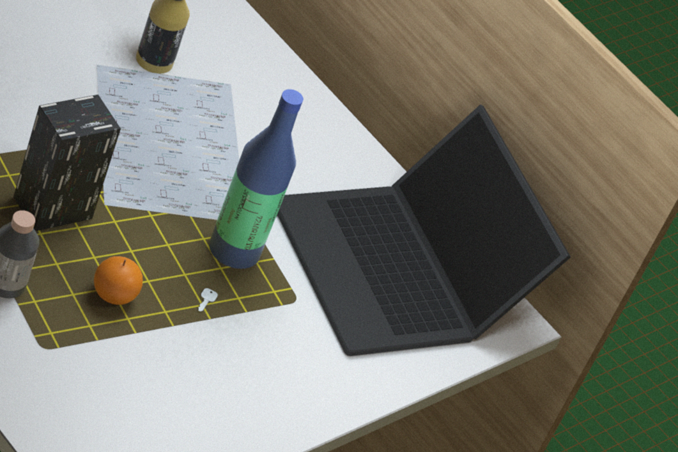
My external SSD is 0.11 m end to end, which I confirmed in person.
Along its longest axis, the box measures 0.2 m.
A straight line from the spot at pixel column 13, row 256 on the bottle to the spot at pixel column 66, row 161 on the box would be 0.16 m long.
